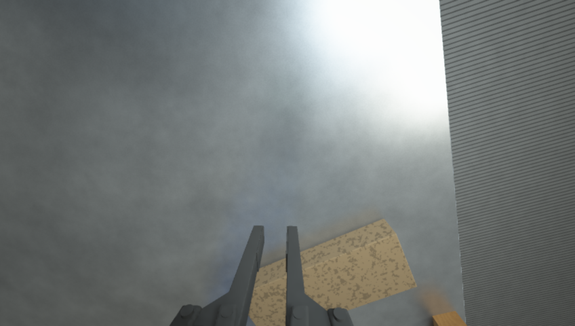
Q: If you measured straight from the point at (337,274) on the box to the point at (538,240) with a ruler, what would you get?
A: Approx. 197.3 centimetres.
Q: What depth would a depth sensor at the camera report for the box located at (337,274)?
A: Approx. 20.7 centimetres.
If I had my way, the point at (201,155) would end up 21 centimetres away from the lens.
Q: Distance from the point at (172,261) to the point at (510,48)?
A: Approx. 160.3 centimetres.
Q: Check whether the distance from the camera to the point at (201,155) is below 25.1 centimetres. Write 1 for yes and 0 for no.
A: 1
